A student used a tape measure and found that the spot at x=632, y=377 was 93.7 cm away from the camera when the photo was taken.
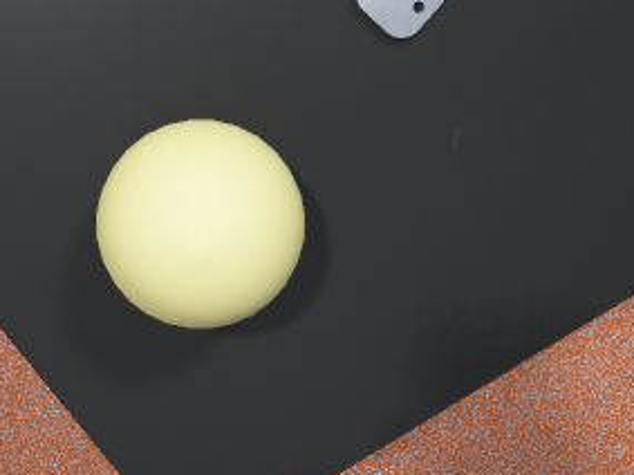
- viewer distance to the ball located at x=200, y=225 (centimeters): 20.7
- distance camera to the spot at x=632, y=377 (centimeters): 93.7
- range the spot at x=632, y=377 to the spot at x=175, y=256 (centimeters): 82.7
